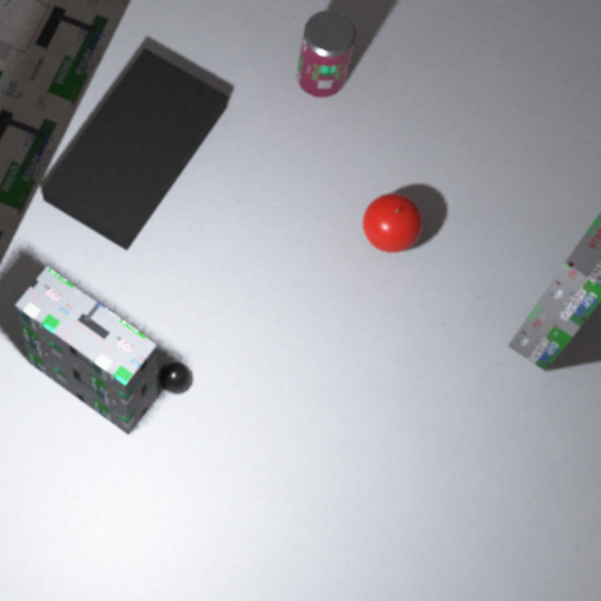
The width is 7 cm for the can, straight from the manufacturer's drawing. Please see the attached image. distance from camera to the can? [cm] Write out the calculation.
Real span ≈ 7.0 cm (given)
Endpoints: (301, 48), (349, 59)
Apparent span = √((349 - 301)² + (59 - 48)²) = 49 px
Focal length ≈ 1600 px
Distance from the camera = focal length × real span / apparent span = 1600 × 7.0 / 49 = 228.6 cm
